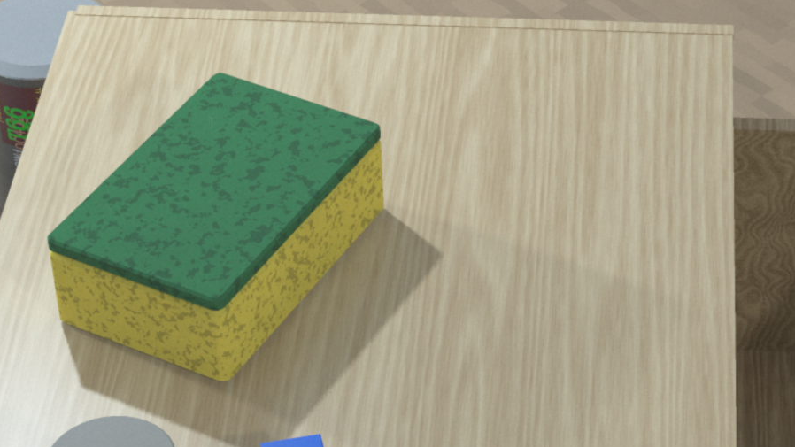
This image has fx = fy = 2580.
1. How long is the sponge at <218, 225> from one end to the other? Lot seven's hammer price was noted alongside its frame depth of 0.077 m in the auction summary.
Approximately 0.119 m.
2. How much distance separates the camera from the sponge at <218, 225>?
Estimated at 0.903 m.
